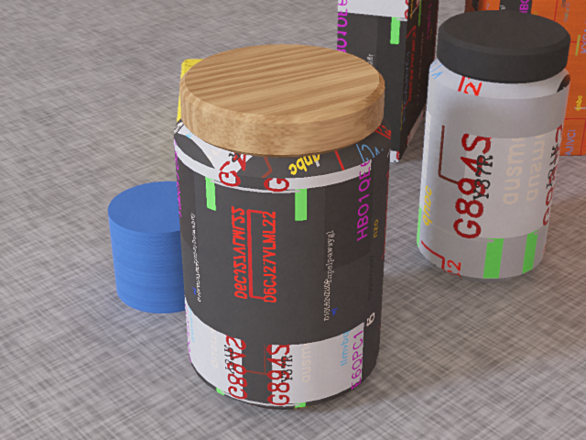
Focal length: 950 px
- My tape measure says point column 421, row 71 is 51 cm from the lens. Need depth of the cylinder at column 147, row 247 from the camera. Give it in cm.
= 35.9
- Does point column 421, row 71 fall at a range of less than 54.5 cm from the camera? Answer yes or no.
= yes
